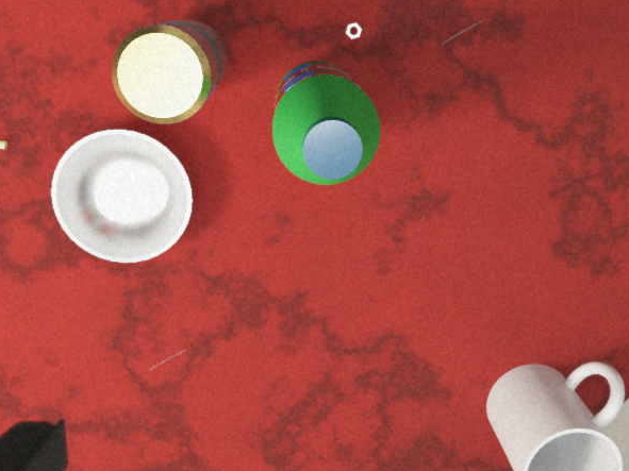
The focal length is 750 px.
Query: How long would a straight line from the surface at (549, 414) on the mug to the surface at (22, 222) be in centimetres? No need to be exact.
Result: approximately 41 cm
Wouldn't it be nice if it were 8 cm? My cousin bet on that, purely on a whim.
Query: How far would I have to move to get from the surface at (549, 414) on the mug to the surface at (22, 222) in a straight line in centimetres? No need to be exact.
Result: approximately 41 cm
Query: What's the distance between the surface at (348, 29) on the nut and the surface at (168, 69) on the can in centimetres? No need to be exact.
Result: approximately 17 cm
